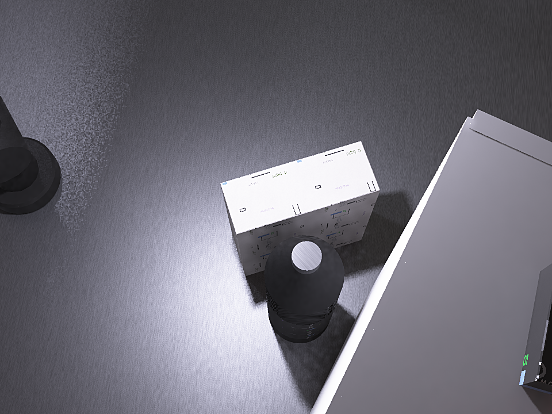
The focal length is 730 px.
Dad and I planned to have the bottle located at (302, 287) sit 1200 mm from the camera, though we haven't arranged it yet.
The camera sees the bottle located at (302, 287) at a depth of 754 mm.
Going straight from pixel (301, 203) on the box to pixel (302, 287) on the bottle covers 124 mm.
